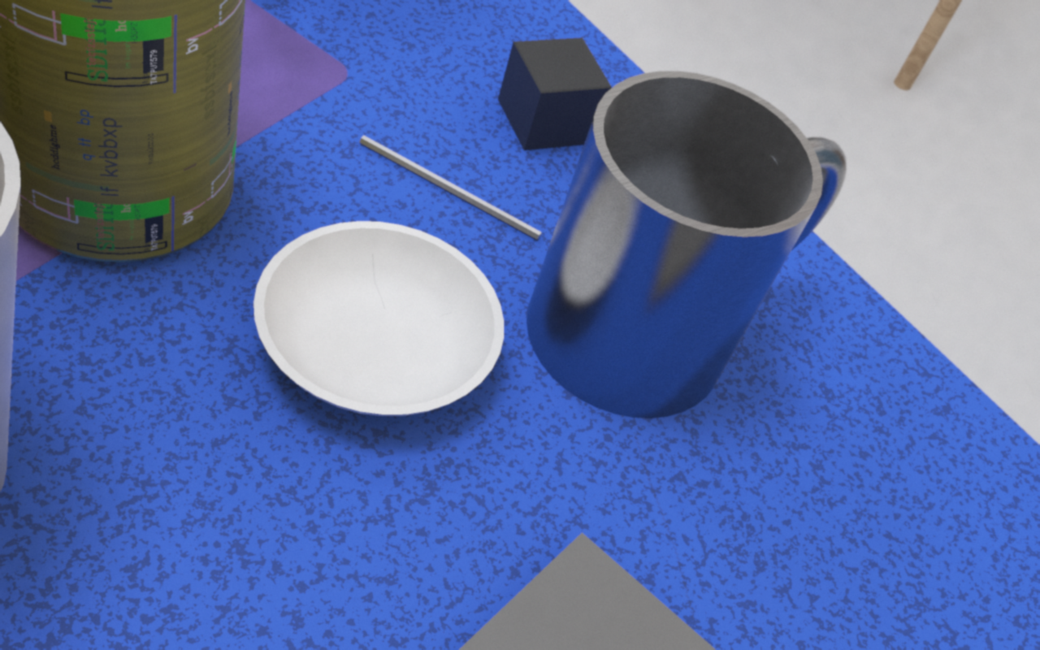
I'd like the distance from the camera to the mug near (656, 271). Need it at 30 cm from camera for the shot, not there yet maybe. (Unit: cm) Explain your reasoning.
Physical size ≈ 6.7 cm
Opposite edges: (569, 187), (761, 302)
Size in pixels = √((761 - 569)² + (302 - 187)²) = 224 px
Focal length ≈ 1240 px
Depth = focal length · physical size / size in pixels = 1240 · 6.7 / 224 = 37.1 cm
